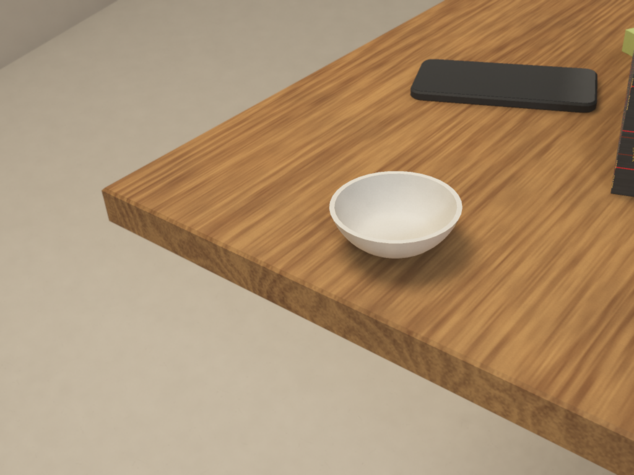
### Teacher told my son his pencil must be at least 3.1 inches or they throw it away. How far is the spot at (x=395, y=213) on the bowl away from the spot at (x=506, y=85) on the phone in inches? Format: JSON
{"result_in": 7.9}

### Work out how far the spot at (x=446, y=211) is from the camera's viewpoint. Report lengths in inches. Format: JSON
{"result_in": 18.6}

